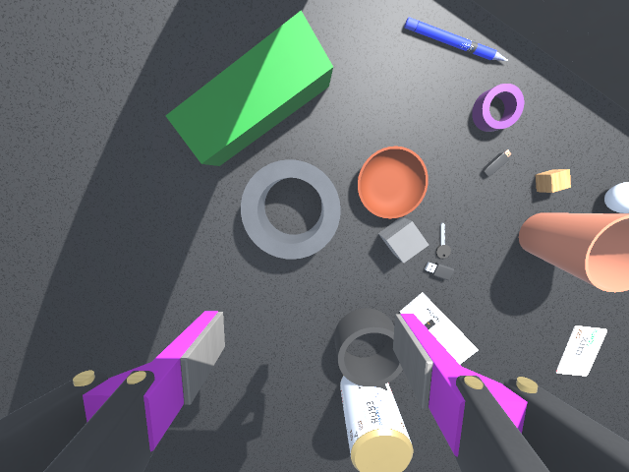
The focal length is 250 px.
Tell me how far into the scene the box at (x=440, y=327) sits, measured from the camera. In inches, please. 12in
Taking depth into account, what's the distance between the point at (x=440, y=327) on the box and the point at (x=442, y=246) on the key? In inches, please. 4.3in
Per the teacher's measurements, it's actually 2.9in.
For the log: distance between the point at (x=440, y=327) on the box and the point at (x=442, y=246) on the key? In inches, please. 2.9in
